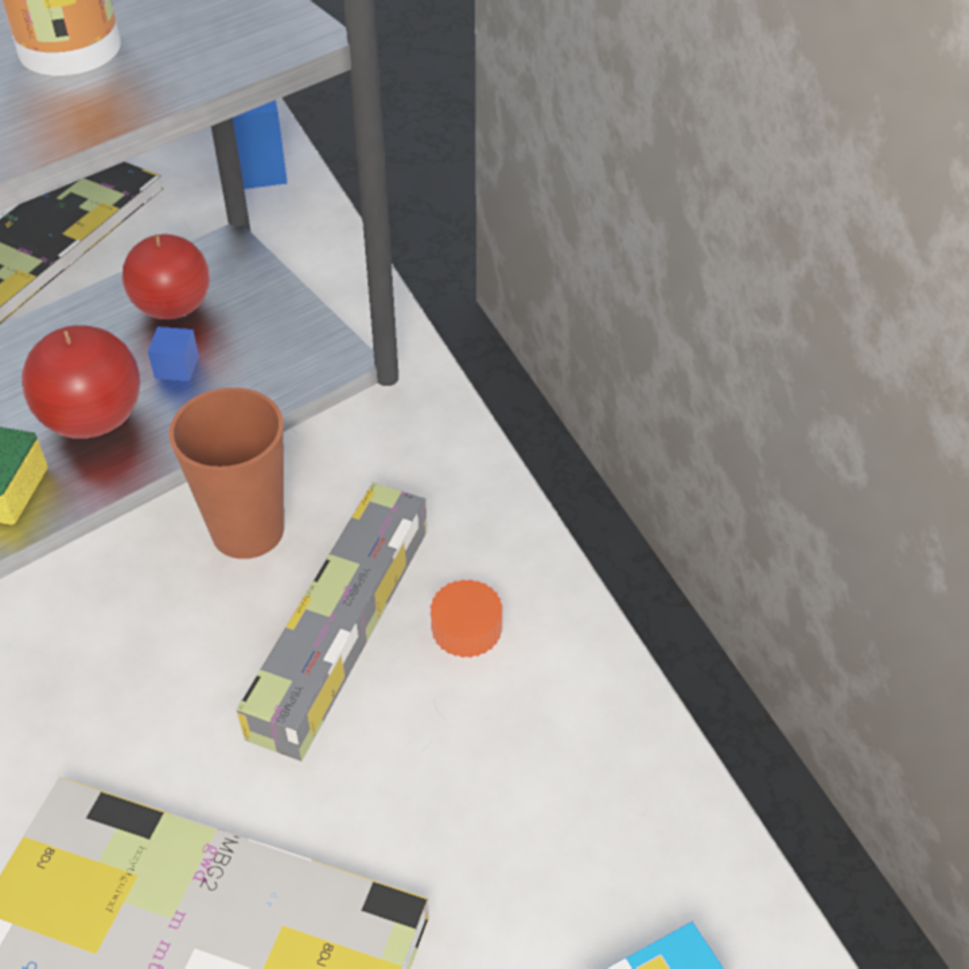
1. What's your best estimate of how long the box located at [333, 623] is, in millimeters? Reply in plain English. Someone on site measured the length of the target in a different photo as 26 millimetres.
The overall length of the box located at [333, 623] works out to 201 millimetres.
